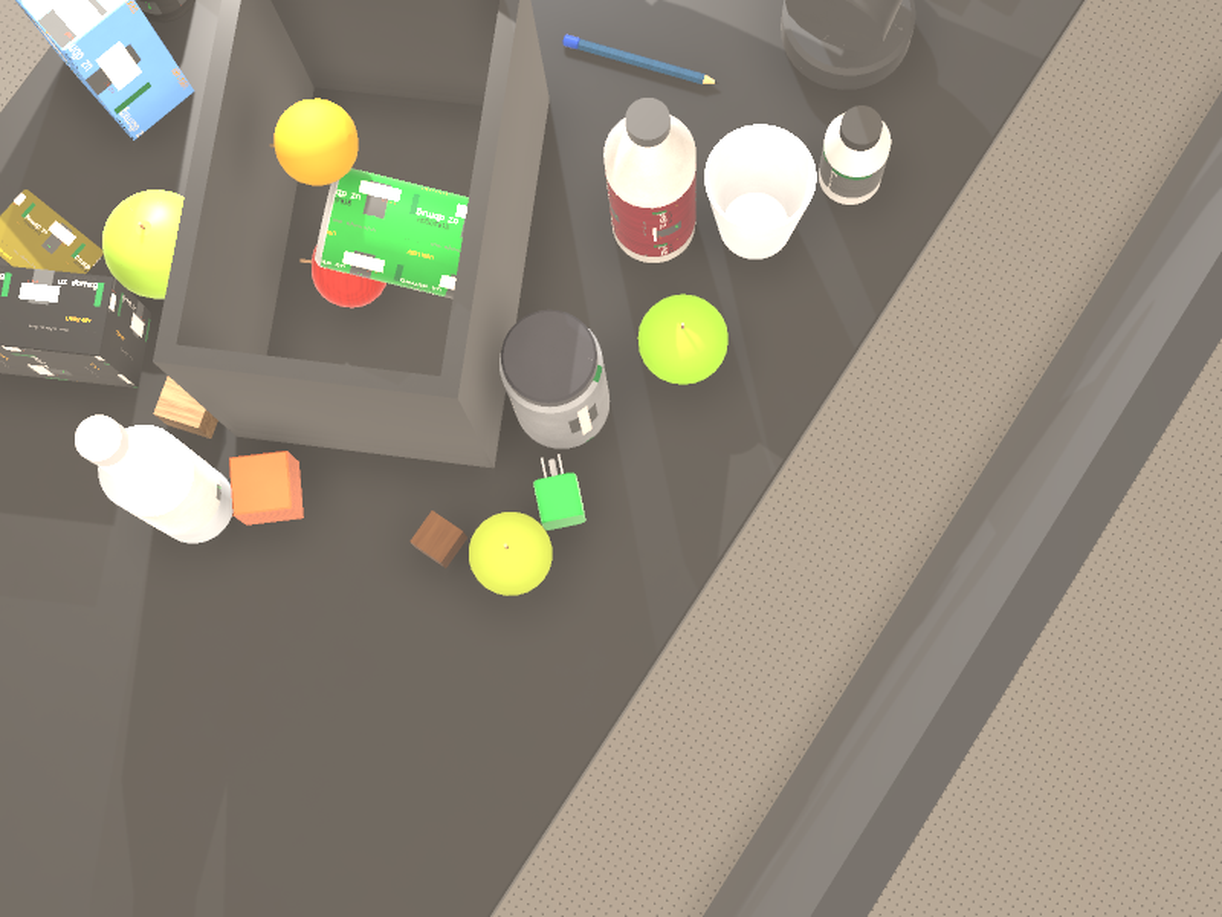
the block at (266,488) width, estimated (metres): 0.05
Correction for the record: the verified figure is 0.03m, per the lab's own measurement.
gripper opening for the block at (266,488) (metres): 0.03
